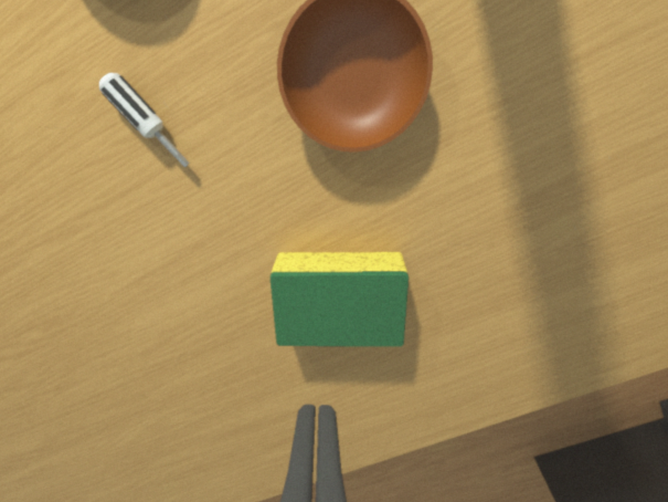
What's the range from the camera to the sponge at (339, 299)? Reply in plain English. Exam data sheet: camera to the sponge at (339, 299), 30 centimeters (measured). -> That's given as 30 centimeters.
